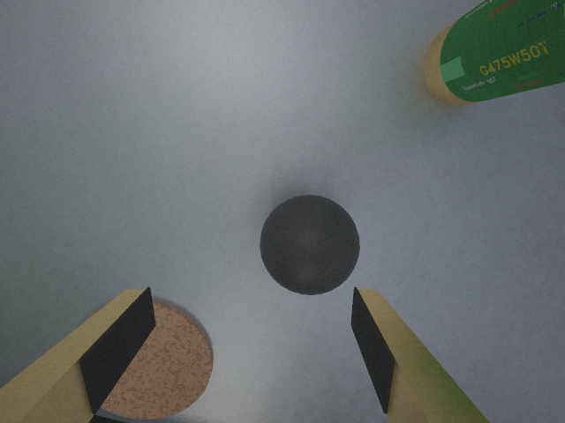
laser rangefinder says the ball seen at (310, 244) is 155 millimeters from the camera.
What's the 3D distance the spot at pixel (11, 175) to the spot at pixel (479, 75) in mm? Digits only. 345
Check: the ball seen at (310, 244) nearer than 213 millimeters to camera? yes
